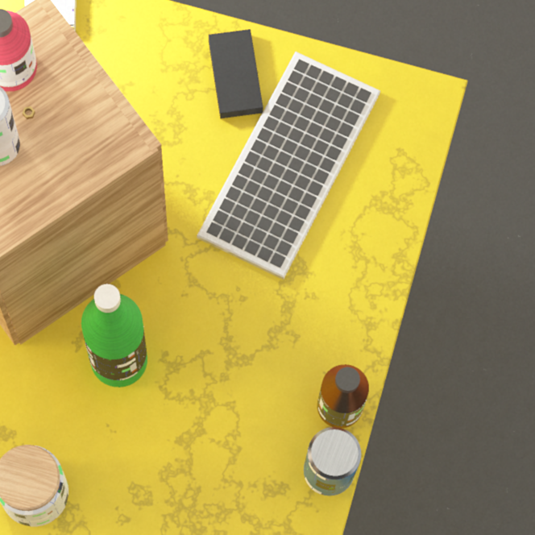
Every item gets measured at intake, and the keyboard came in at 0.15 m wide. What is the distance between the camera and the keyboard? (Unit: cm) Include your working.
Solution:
True size = 15.0 cm (your figure)
Opposite edges: (246, 142), (331, 186)
Apparent size = sqrt((331 - 246)**2 + (186 - 142)**2) = 96 px
Focal length ~ 1890 px
Distance = focal length * true size / apparent size = 1890 * 15.0 / 96 = 295.3 cm
